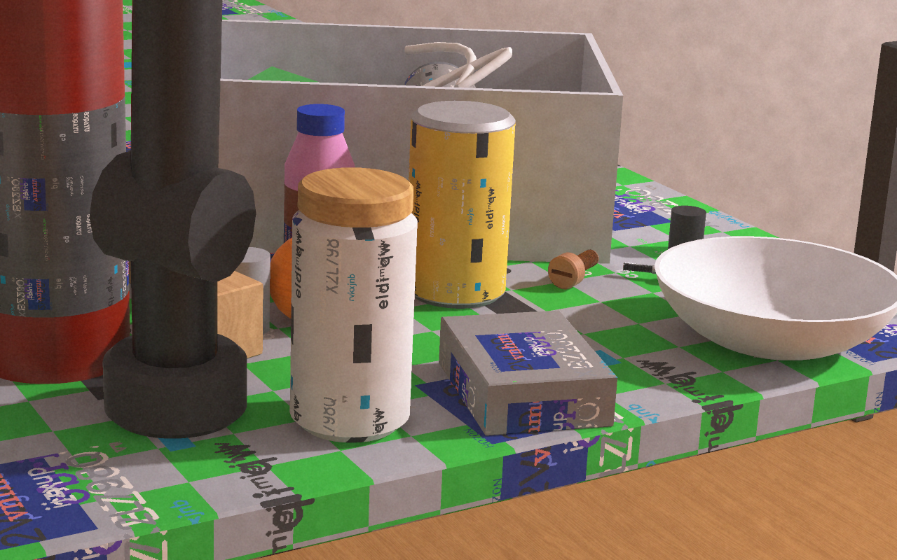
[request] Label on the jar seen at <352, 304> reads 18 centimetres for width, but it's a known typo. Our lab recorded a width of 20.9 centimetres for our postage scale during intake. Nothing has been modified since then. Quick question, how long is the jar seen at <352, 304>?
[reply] Approximately 14.4 centimetres
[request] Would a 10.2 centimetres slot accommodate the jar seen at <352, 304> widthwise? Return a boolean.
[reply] True
